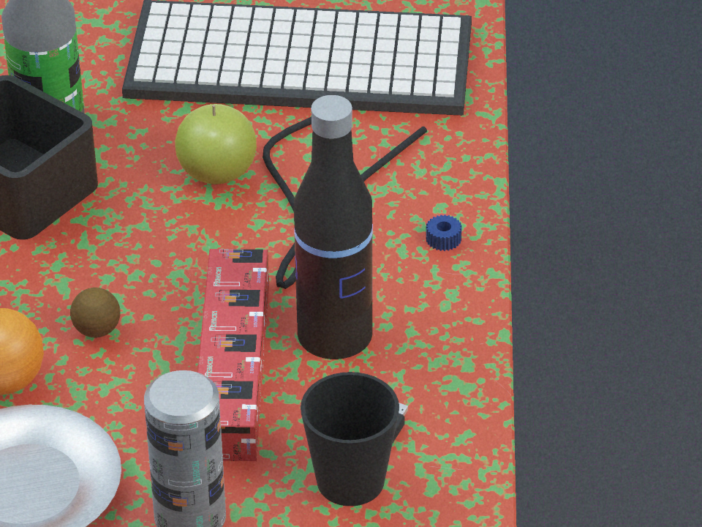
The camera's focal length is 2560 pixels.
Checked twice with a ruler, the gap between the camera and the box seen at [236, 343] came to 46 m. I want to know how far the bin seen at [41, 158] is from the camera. 2.1 m
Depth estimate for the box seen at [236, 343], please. 46 m can't be right. It looks like about 1.98 m.
